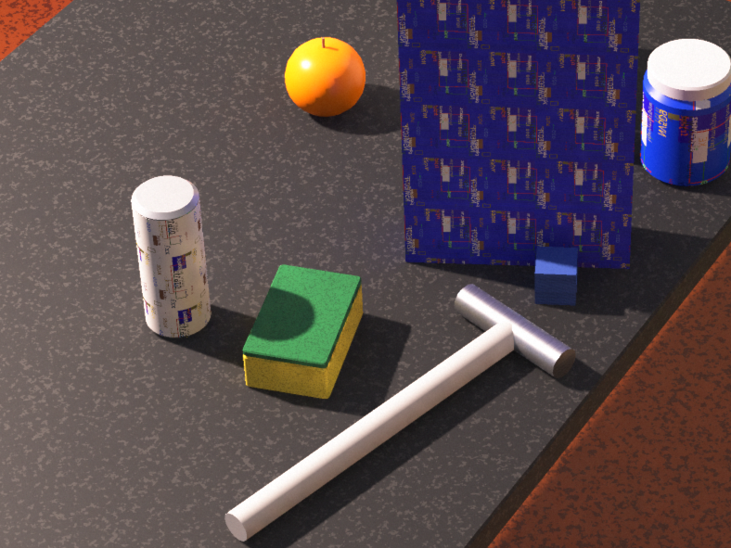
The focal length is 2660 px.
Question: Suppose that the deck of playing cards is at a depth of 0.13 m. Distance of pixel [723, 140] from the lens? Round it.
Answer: about 2.3 m

